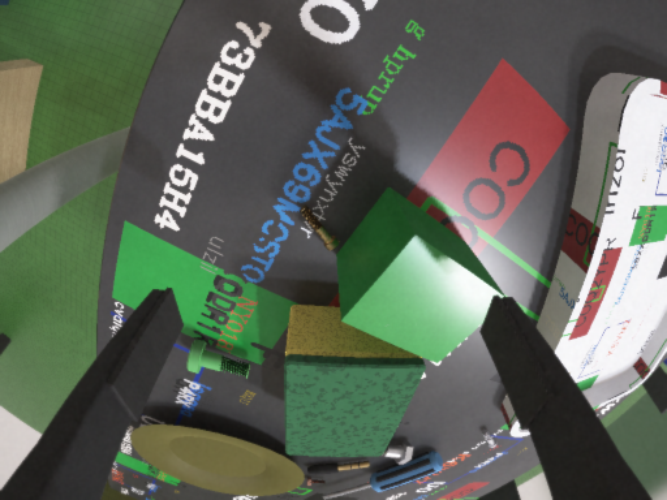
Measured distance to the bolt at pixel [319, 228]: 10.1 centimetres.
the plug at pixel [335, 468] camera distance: 19 centimetres.
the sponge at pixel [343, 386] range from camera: 10 centimetres.
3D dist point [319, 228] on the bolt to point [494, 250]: 6.6 centimetres.
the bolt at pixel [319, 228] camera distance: 10.1 centimetres.
